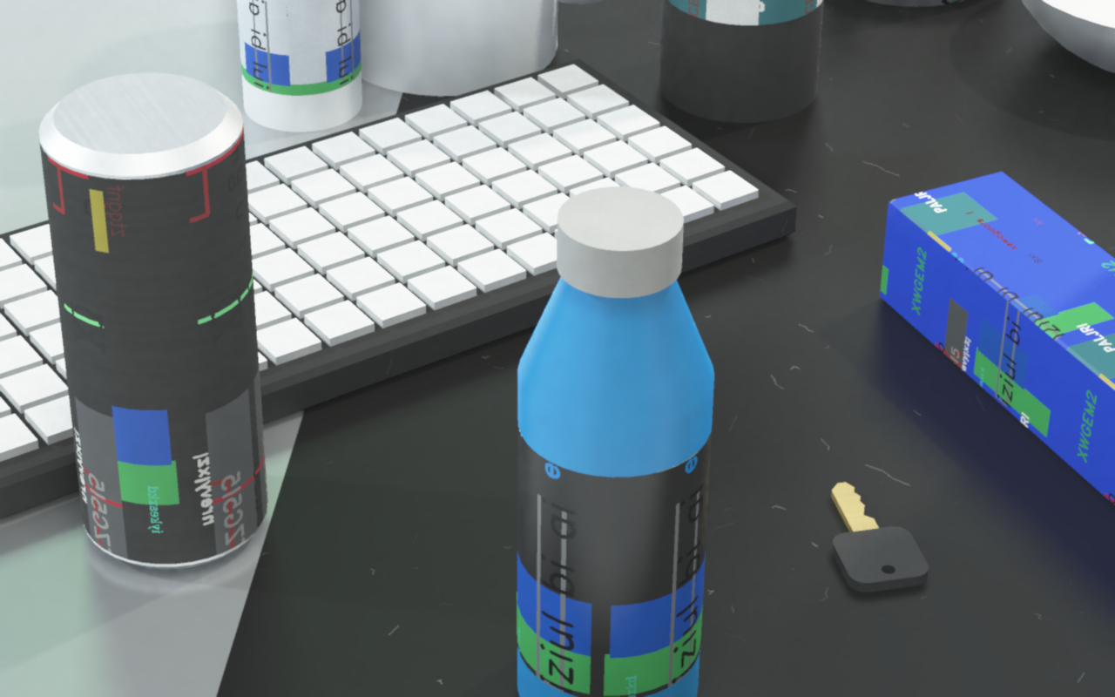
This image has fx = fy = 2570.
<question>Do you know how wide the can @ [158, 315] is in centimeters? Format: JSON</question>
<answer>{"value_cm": 5.2}</answer>
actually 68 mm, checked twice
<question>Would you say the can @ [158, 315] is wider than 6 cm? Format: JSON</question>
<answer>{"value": true}</answer>
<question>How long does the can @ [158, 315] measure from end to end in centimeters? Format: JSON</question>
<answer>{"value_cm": 18.3}</answer>
